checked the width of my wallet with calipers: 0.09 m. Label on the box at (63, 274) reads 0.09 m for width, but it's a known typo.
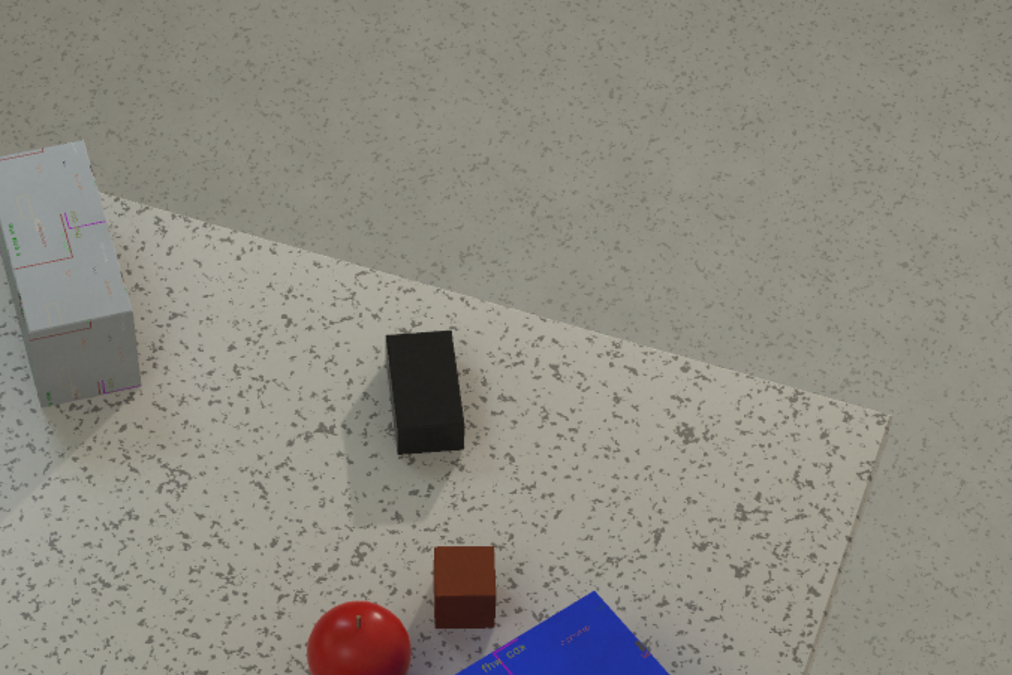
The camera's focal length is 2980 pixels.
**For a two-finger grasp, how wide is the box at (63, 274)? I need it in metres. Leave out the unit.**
0.07

